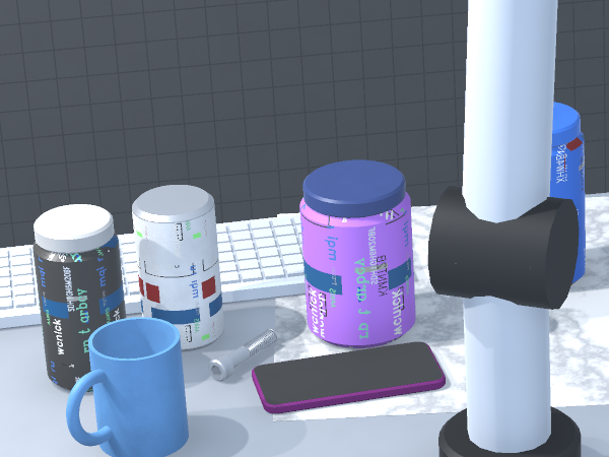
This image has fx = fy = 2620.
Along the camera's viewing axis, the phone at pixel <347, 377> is 2.04 m out.
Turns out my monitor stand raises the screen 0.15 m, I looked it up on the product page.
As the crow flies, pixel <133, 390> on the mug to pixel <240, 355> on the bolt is 0.16 m.
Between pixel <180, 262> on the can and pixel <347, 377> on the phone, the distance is 0.16 m.
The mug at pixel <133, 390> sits 1.93 m from the camera.
